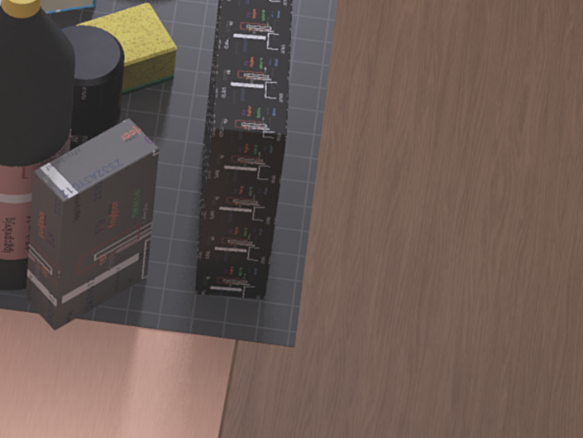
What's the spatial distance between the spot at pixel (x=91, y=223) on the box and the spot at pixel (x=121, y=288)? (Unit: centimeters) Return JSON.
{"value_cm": 12}

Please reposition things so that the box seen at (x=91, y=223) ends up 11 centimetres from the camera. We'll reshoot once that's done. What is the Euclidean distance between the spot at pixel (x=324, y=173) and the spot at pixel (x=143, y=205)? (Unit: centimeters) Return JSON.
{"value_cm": 109}

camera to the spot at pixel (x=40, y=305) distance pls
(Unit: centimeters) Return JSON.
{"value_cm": 317}

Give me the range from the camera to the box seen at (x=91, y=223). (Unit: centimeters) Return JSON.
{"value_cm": 310}

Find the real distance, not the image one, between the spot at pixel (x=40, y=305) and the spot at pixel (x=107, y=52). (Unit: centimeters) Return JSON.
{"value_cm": 21}

